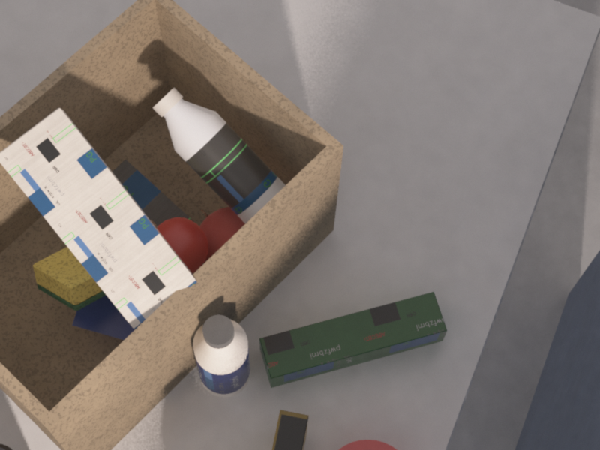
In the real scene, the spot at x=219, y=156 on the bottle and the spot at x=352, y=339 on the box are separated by 245mm, point to point.
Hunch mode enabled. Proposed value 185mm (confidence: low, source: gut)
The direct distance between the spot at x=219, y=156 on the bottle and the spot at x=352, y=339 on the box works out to 245mm.
